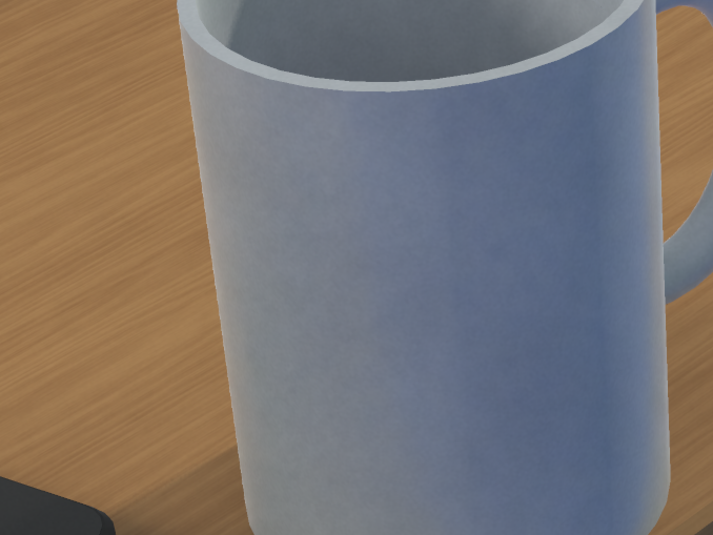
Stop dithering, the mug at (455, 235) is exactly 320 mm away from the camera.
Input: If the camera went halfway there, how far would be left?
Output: Going by the figure you gave, it's 160 mm.
